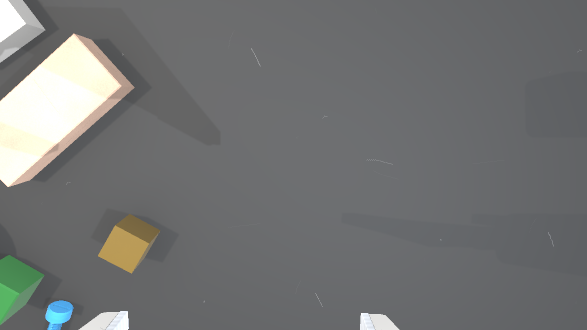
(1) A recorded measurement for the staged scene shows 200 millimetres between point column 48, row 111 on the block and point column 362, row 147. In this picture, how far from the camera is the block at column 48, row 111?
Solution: ~213 millimetres.
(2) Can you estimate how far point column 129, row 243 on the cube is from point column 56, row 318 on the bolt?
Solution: ~81 millimetres.
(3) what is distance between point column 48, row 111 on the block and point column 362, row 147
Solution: 200 millimetres.
